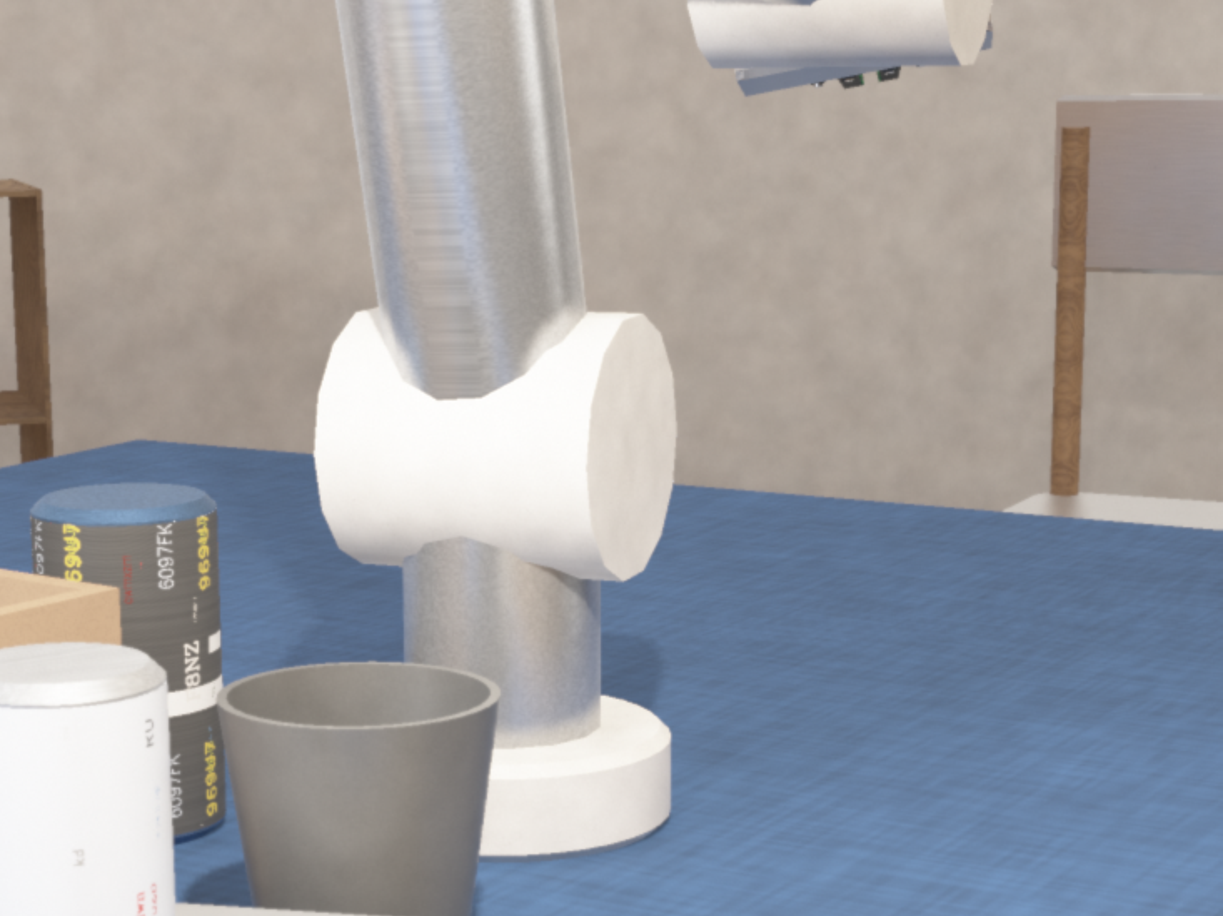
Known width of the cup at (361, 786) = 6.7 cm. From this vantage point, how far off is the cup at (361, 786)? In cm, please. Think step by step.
Physical size = 6.7 cm (your figure)
Opposite edges: (230, 779), (486, 795)
Apparent size = sqrt((486 - 230)**2 + (795 - 779)**2) = 256 px
Focal length ~ 2750 px
Distance from the camera = focal length * physical size / apparent size = 2750 * 6.7 / 256 = 72.0 cm
